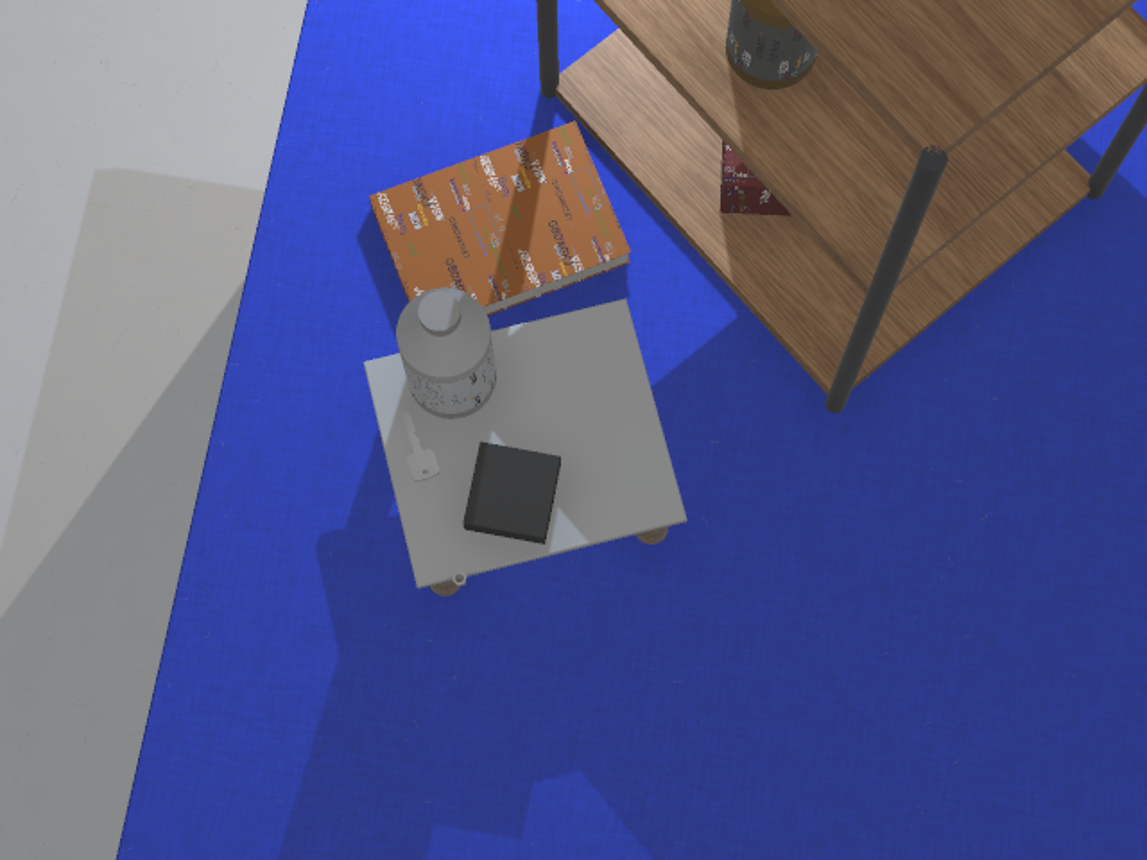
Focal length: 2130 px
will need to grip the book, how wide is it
0.13 meters

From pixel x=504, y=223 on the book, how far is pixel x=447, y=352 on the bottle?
0.26 meters

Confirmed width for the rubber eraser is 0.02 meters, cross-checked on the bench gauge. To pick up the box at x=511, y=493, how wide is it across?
0.06 meters

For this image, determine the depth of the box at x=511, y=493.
1.62 meters

